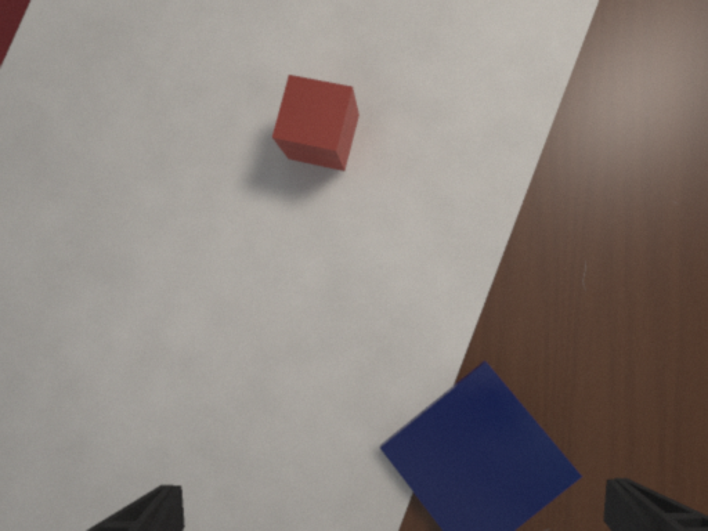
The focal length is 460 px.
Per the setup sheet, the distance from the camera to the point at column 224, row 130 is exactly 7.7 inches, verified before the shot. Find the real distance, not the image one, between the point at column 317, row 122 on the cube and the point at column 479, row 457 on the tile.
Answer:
around 5.3 inches
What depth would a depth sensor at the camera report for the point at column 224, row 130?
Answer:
7.7 inches
